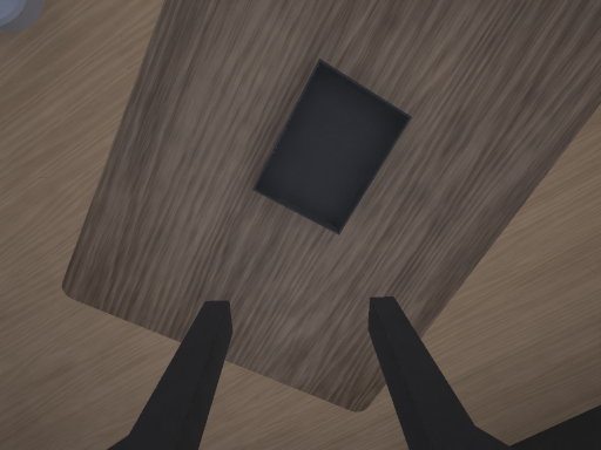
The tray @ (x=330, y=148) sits 0.32 m from the camera.
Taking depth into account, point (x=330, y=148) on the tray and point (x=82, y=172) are 0.26 m apart.
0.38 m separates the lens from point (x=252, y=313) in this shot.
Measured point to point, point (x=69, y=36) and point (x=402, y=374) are 0.38 m apart.
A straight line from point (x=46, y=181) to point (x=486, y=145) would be 0.47 m long.
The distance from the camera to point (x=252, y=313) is 0.38 m.
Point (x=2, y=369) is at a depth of 0.39 m.
